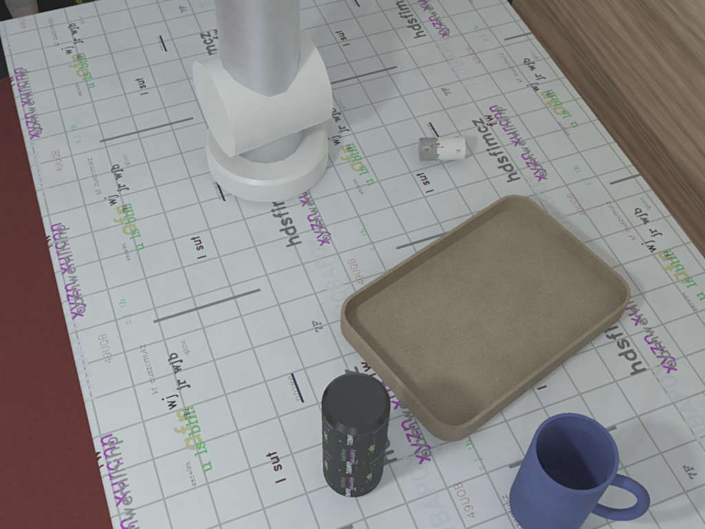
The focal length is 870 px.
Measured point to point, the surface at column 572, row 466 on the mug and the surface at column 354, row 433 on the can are 22 cm apart.
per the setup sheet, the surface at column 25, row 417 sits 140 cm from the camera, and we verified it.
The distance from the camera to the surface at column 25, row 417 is 140 cm.
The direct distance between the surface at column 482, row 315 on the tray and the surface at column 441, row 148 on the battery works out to 20 cm.
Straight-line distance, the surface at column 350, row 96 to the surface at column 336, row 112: 3 cm.
